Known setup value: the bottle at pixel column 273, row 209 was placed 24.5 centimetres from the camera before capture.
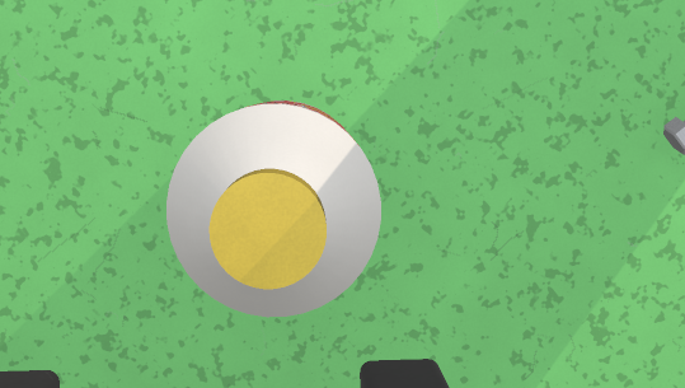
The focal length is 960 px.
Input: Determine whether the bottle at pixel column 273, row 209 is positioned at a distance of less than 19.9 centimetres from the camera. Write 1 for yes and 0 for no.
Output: 0
